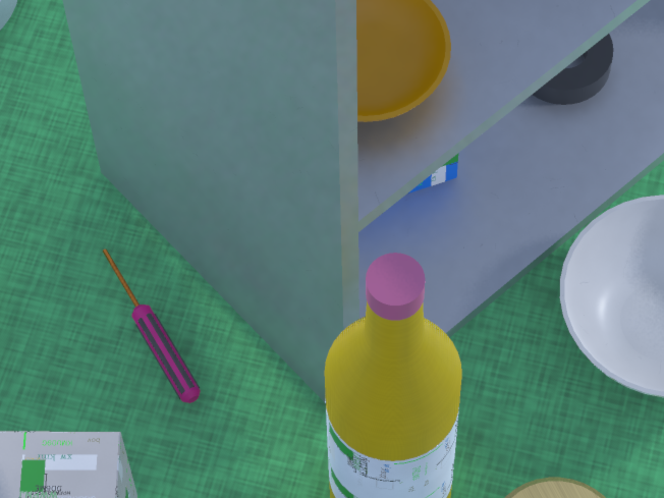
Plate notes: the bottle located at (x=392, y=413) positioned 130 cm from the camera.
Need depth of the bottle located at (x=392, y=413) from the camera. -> 130 cm
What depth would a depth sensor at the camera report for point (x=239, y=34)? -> 121 cm
